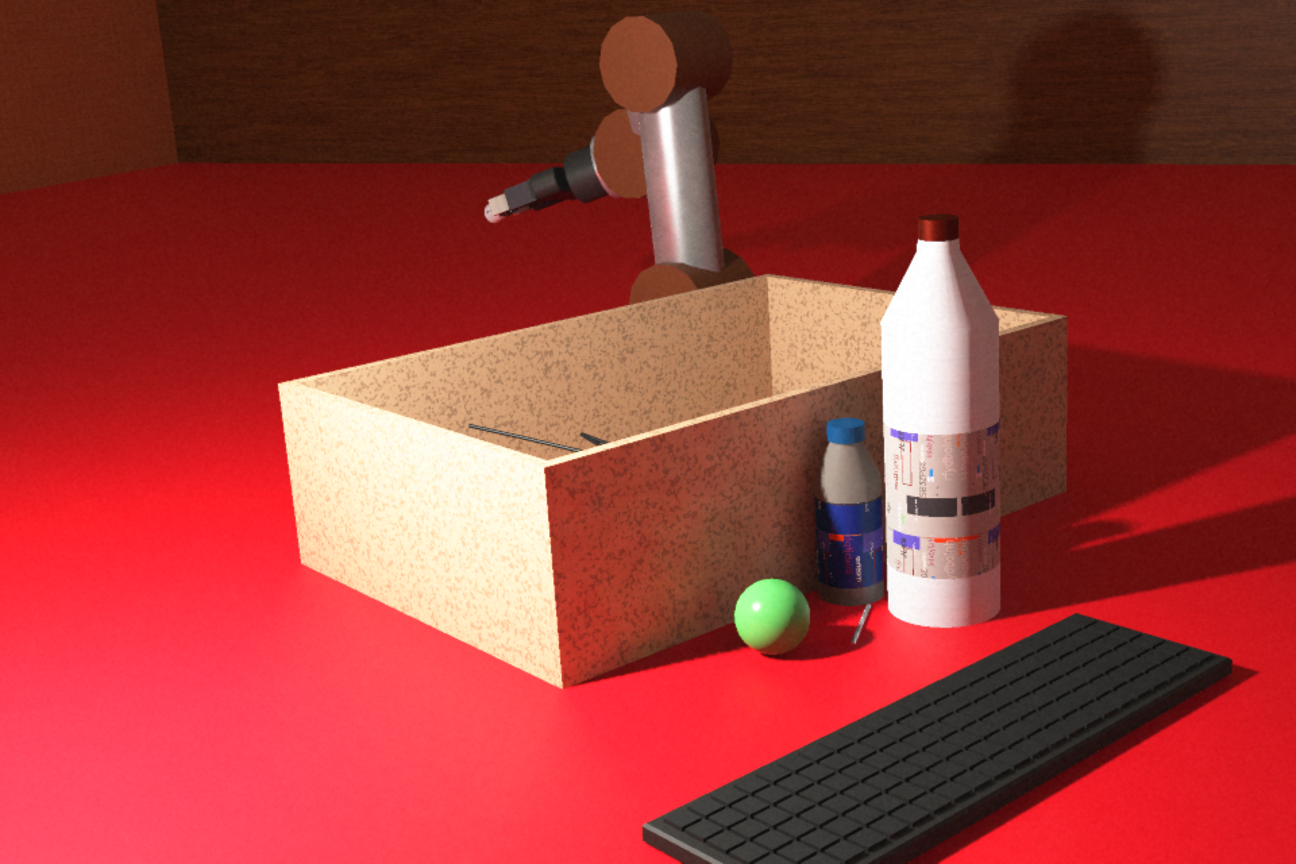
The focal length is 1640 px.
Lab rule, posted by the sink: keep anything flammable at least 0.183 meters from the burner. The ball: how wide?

around 0.055 meters

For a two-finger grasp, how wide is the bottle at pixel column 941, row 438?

around 0.086 meters

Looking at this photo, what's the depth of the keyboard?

around 1.032 meters

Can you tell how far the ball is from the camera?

around 1.206 meters

